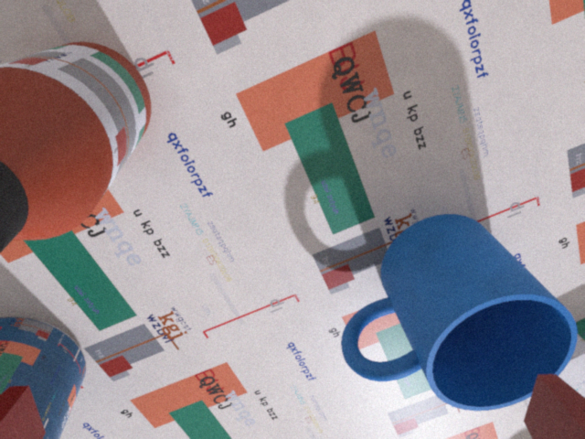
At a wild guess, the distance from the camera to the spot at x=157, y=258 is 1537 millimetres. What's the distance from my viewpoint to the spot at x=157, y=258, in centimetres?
about 26.4 cm

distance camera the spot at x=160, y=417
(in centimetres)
about 32.4 cm

